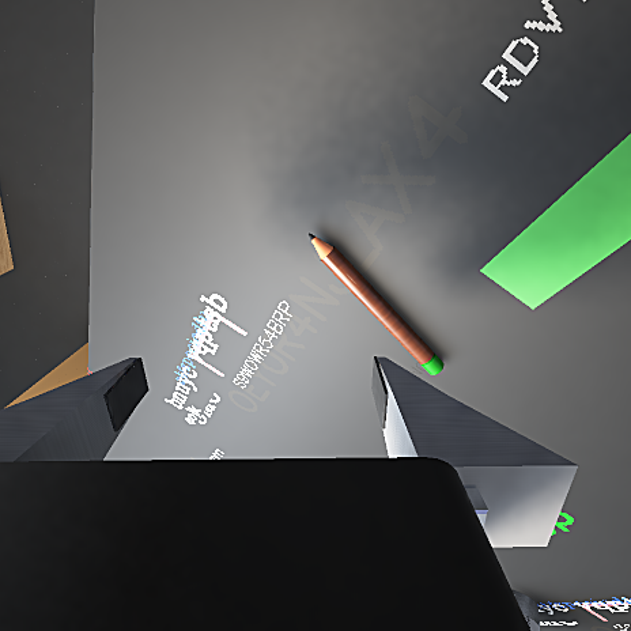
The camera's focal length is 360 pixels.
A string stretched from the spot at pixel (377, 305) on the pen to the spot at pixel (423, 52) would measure 8.9 centimetres.
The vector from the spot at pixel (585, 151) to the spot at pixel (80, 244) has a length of 156.9 centimetres.
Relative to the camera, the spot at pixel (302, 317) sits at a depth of 19.3 centimetres.
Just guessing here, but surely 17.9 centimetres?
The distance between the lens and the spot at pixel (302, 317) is 19.3 centimetres.
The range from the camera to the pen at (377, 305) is 16.1 centimetres.
